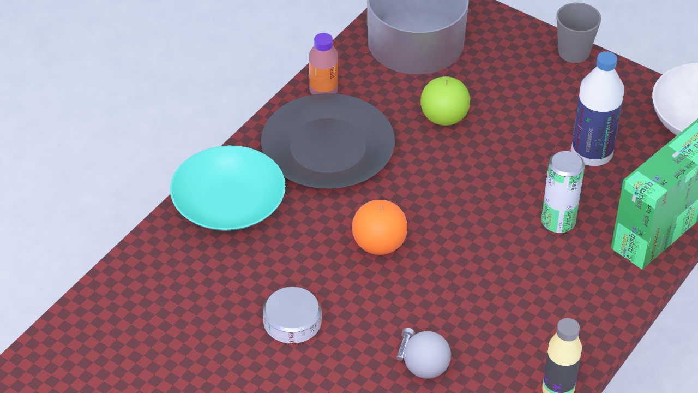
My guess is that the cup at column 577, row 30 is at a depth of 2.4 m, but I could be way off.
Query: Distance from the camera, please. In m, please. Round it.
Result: 2.8
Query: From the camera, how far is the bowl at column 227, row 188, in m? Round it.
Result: 2.7
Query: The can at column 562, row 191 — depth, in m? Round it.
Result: 2.5
